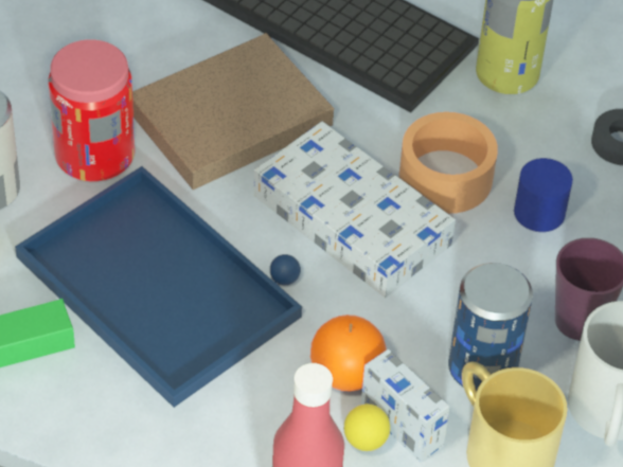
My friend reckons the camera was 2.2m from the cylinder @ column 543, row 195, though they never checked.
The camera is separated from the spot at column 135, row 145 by 2.06m.
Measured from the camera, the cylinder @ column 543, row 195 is 1.96m away.
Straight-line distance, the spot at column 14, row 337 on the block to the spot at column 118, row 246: 0.17m.
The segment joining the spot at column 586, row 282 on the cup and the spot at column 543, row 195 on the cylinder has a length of 0.1m.
